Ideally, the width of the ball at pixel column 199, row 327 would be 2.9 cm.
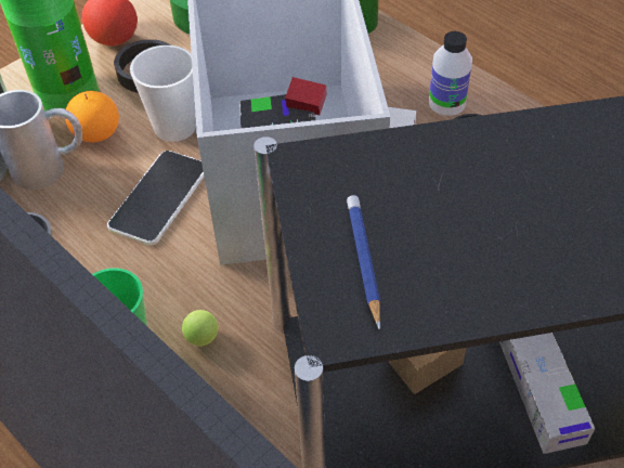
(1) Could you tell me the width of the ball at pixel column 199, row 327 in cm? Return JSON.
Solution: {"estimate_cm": 3.8}
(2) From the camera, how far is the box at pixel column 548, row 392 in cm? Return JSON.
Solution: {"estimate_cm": 88.9}
